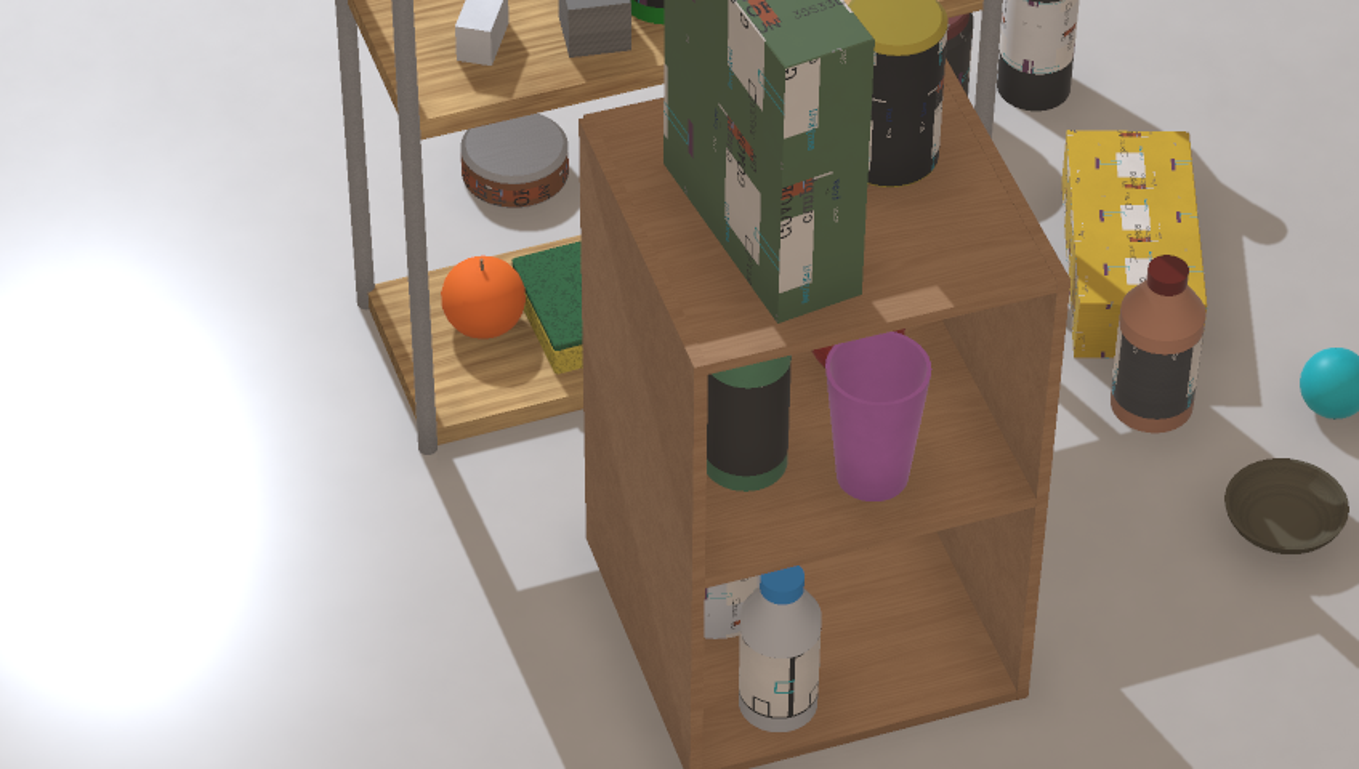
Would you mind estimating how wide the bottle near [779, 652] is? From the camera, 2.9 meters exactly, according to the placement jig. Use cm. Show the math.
Distance ≈ 290.0 cm (from the question)
Edge pixels: (741, 647), (819, 650)
Size in pixels = √((819 - 741)² + (650 - 647)²) = 78 px
Focal length ≈ 4130 px
Real size = distance × size in pixels / focal length = 290.0 × 78 / 4130 = 5.5 cm
